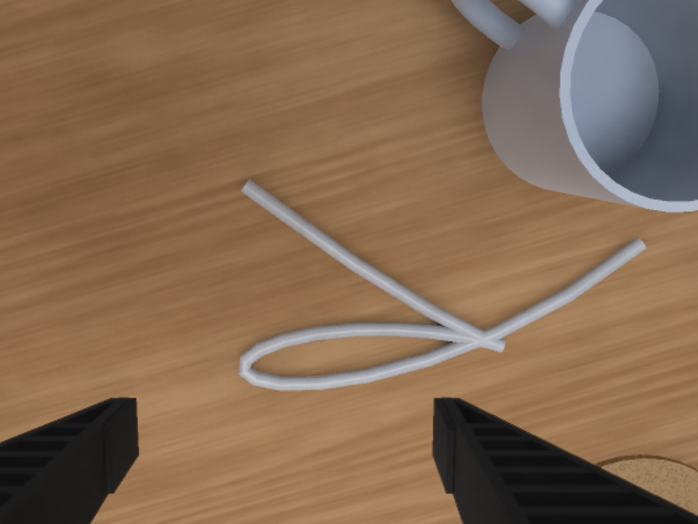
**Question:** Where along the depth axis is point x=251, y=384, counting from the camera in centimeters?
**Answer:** The camera is separated from point x=251, y=384 by 30.2 centimeters.

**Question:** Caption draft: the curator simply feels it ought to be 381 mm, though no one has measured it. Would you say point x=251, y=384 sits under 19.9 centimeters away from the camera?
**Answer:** no

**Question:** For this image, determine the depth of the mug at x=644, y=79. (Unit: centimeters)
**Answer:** The mug at x=644, y=79 is at a depth of 28.7 centimeters.

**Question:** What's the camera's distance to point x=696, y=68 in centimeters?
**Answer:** Relative to the camera, point x=696, y=68 sits at a depth of 25.9 centimeters.

